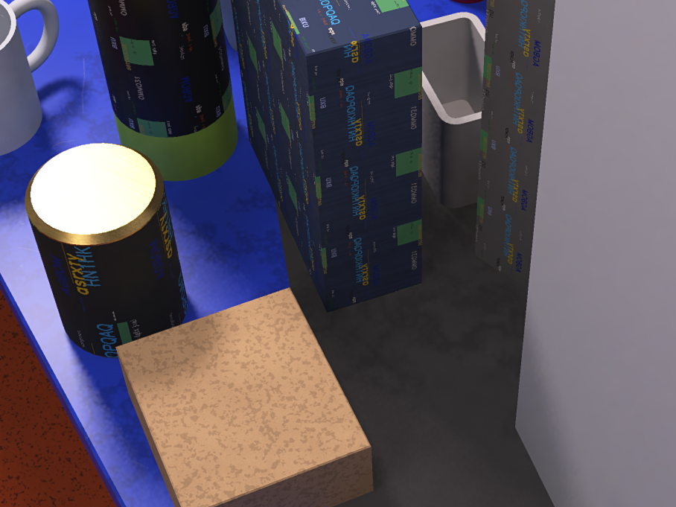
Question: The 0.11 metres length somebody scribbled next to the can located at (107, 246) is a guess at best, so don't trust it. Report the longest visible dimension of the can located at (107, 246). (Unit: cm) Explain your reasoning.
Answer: Distance from the camera ≈ 82.2 cm
Edges: (79, 146), (140, 338)
Size in pixels = √((140 − 79)² + (338 − 146)²) = 201 px
Focal length ≈ 1470 px
Real size = distance from the camera × size in pixels / focal length = 82.2 × 201 / 1470 = 11.2 cm
